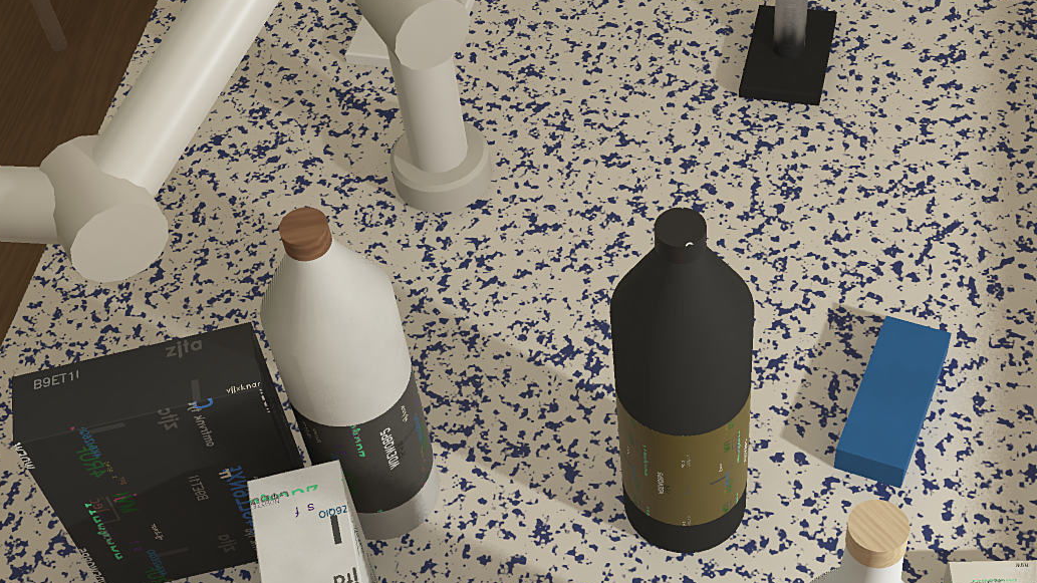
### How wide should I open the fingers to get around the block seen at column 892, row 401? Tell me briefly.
Just about 5 cm.

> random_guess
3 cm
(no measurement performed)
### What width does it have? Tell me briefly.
roughly 5 cm

